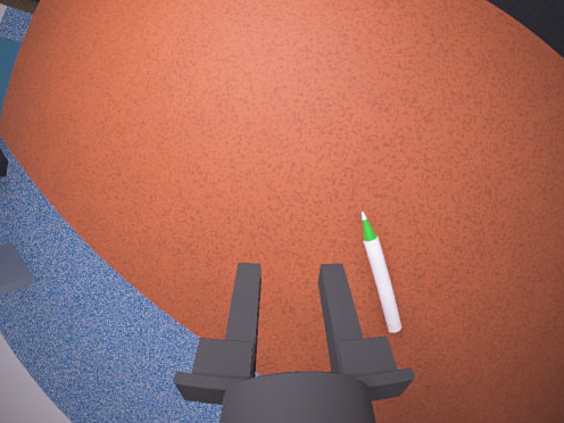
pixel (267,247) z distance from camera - 29 cm
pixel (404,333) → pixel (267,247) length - 18.1 cm
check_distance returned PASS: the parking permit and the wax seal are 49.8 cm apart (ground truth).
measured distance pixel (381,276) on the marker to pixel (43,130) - 57.7 cm
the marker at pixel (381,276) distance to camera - 25.2 cm
